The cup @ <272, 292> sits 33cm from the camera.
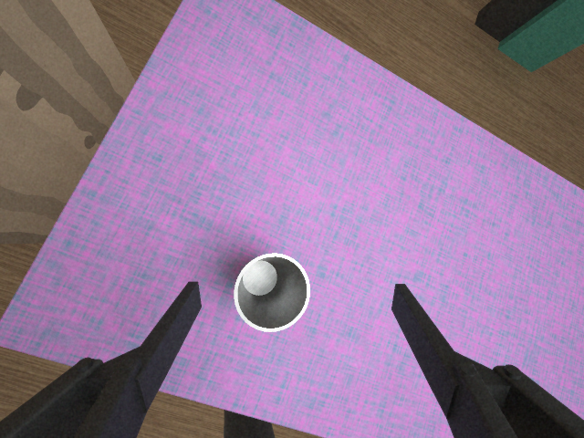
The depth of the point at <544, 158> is 171cm.
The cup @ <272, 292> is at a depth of 33cm.
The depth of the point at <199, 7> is 35cm.
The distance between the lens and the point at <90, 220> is 30cm.
